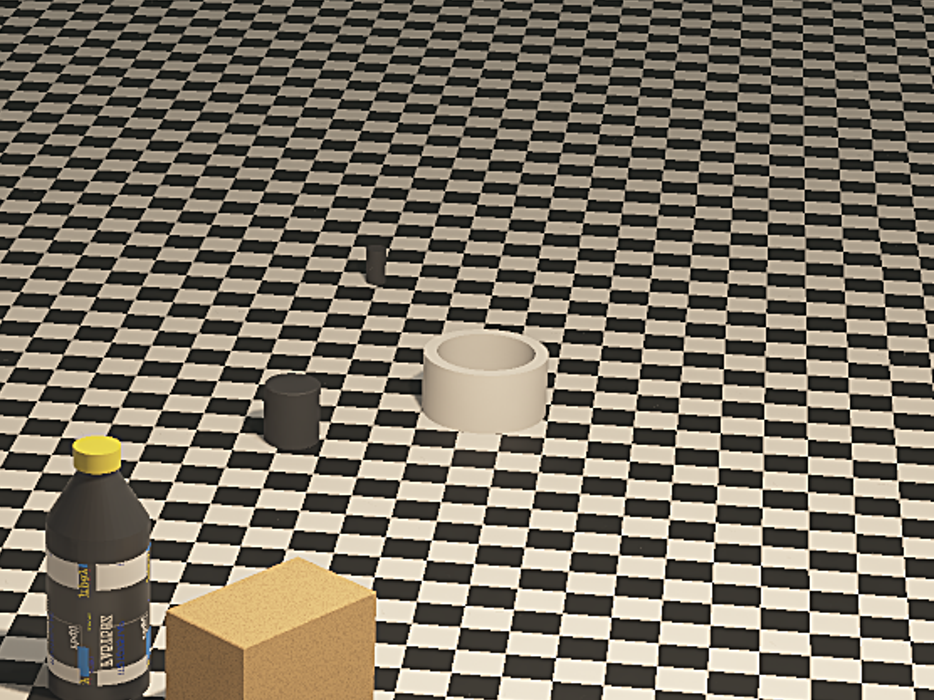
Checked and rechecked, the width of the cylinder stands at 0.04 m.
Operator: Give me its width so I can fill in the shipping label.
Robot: 0.04 m
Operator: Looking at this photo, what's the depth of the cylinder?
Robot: 2.29 m
